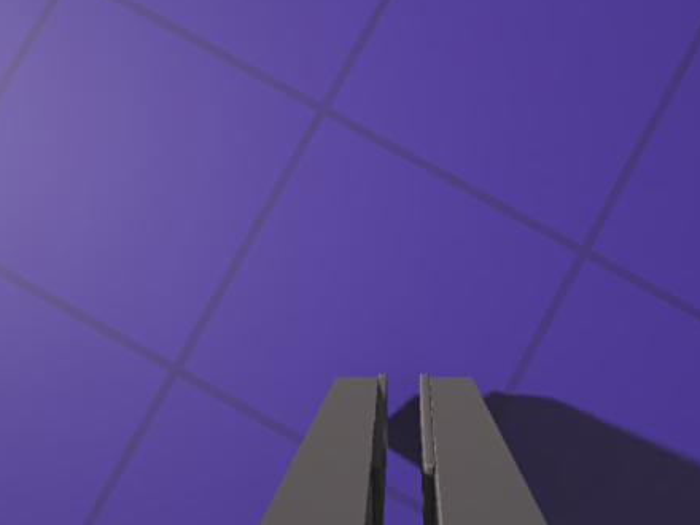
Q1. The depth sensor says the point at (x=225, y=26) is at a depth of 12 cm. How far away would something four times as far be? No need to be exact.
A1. That comes to 48 cm.

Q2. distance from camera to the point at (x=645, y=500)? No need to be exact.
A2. 11 cm from the camera.

